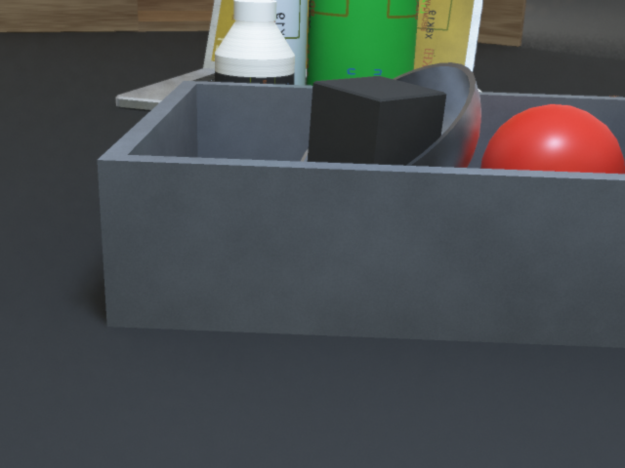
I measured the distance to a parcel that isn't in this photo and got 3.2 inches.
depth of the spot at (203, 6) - 67.2 inches
